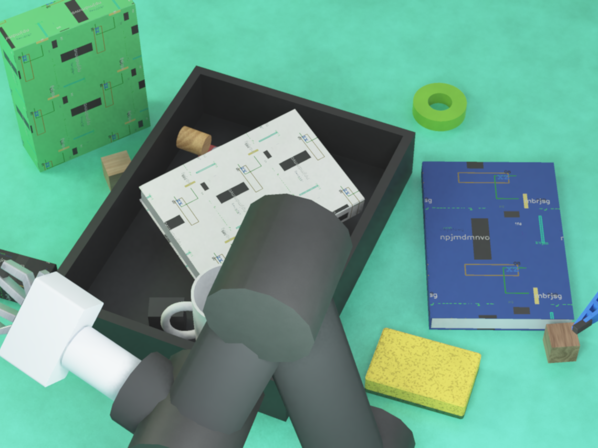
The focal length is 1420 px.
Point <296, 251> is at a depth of 116 cm.
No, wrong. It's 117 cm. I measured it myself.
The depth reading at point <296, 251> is 117 cm.
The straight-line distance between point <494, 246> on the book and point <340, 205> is 19 cm.
